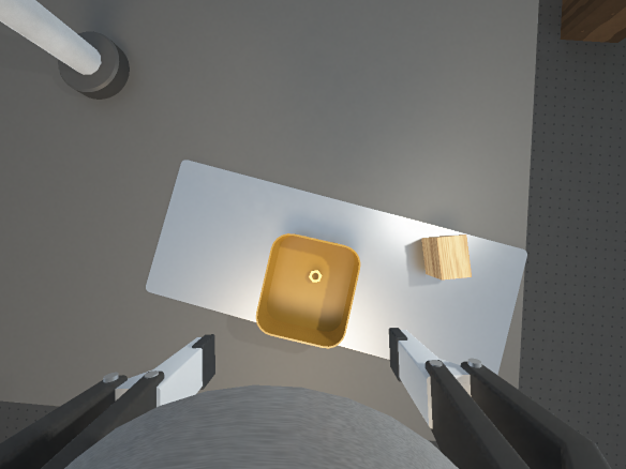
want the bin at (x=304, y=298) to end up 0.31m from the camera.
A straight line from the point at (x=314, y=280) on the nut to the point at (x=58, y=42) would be 0.434m long.
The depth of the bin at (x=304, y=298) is 0.378m.
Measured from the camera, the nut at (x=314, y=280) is 0.369m away.
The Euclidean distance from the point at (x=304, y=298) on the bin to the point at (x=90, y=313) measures 0.318m.
